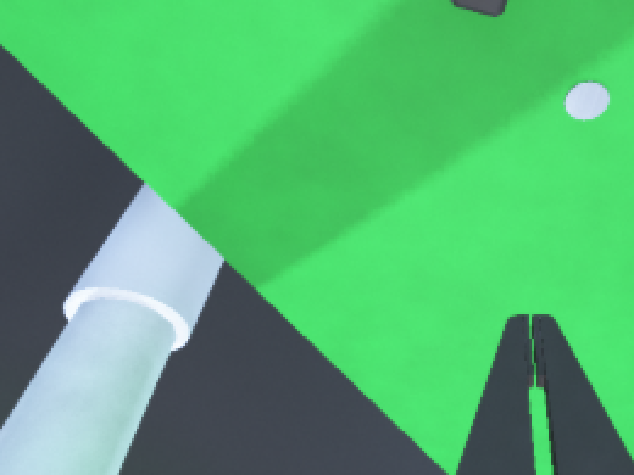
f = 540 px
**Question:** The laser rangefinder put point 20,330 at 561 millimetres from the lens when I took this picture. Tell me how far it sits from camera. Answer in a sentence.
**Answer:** Measured from the camera, point 20,330 is 561 millimetres away.

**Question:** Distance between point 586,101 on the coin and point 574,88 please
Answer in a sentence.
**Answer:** The vector from point 586,101 on the coin to point 574,88 has a length of 11 millimetres.

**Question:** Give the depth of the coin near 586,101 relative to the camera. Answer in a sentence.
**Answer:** The distance between the lens and the coin near 586,101 is 262 millimetres.

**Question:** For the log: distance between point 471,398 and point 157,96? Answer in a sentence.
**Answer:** The vector from point 471,398 to point 157,96 has a length of 386 millimetres.

